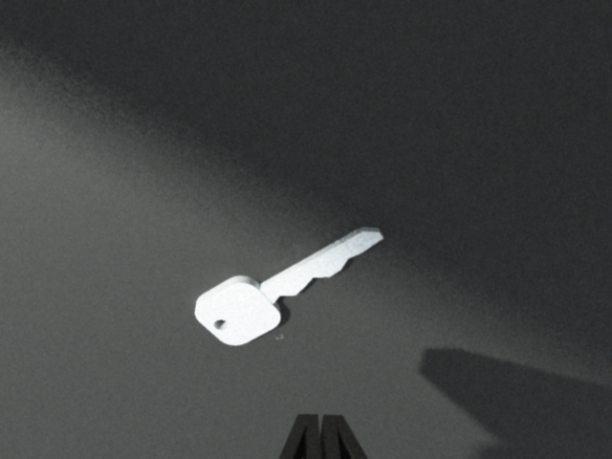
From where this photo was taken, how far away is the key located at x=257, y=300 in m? ~0.124 metres
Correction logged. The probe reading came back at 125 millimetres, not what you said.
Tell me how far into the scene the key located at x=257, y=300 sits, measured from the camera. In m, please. 0.125 metres
